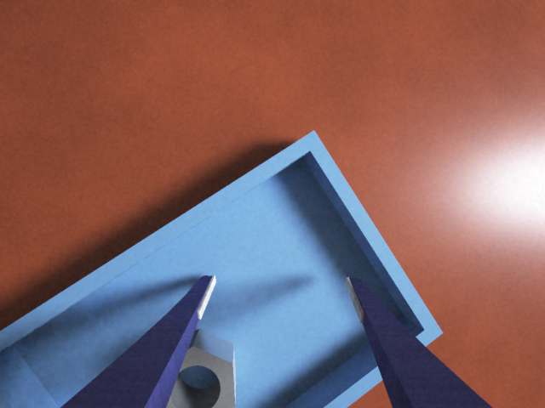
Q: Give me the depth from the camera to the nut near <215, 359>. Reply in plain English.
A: Somewhere near 12 cm.
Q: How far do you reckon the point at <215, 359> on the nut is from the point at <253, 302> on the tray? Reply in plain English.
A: roughly 3 cm
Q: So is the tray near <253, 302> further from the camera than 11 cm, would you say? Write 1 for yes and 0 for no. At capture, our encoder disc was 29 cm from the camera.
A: 1
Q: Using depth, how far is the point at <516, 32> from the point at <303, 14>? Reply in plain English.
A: About 12 cm apart.
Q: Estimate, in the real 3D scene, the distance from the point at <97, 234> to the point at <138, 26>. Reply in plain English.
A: Somewhere around 10 cm.
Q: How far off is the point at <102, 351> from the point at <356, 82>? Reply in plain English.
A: About 18 cm, straight-line.
